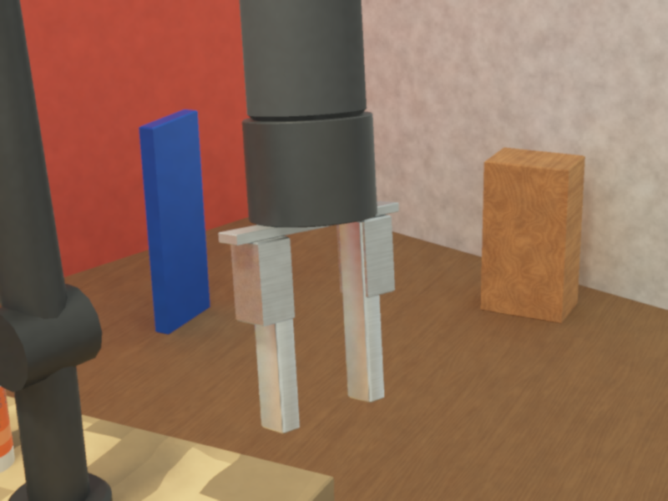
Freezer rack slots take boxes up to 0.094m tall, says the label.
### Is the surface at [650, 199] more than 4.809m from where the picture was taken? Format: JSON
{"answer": false}

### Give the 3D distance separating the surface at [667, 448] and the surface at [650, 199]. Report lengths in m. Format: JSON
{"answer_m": 0.96}

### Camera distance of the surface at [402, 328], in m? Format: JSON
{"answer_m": 3.476}

